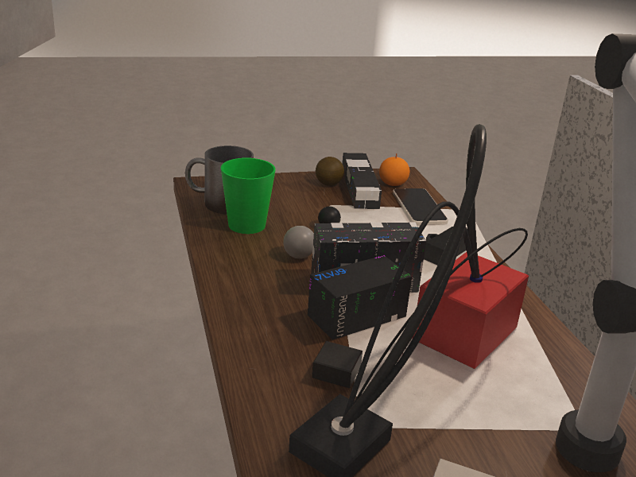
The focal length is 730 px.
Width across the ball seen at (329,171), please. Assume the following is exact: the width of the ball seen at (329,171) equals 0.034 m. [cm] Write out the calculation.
Physical span = 3.4 cm (as stated)
So the width is 3.4 cm.
